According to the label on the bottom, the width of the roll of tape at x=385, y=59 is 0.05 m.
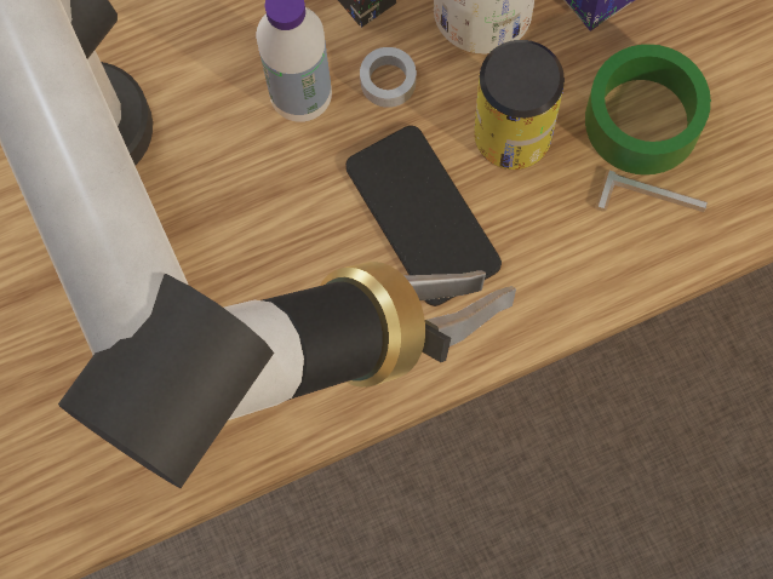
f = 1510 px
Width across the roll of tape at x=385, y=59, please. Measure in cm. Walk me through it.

Physical span = 5.0 cm (from the question)
So the width is 5.0 cm.
